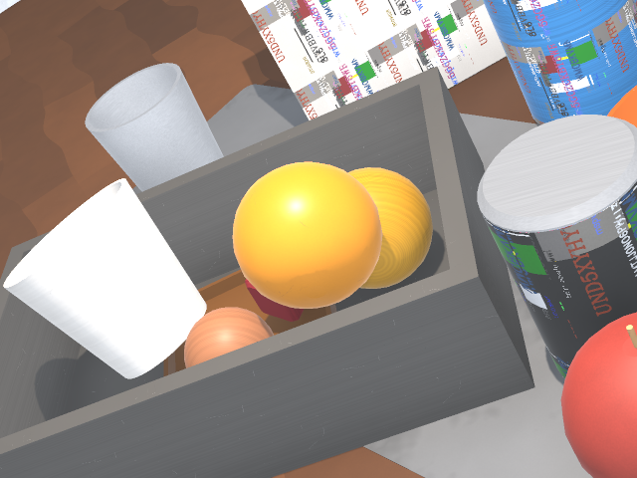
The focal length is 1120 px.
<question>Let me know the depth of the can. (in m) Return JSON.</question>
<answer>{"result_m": 0.445}</answer>
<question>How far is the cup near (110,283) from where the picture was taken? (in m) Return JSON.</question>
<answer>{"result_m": 0.578}</answer>
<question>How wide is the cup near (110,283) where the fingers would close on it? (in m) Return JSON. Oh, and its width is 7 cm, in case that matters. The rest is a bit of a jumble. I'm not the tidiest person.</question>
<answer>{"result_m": 0.07}</answer>
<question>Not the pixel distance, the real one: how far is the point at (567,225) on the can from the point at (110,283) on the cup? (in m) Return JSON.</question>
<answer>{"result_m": 0.24}</answer>
